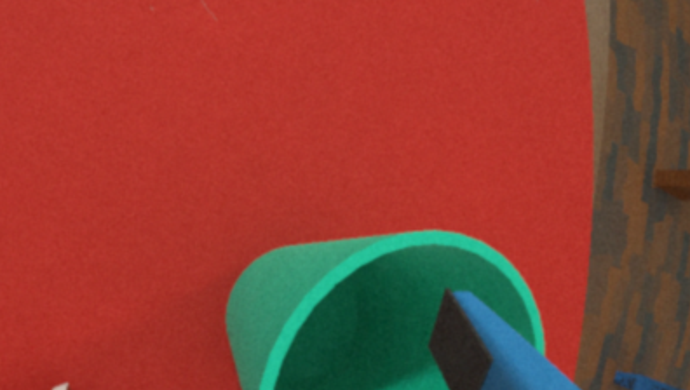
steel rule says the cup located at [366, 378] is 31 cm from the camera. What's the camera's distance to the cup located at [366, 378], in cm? 31 centimetres
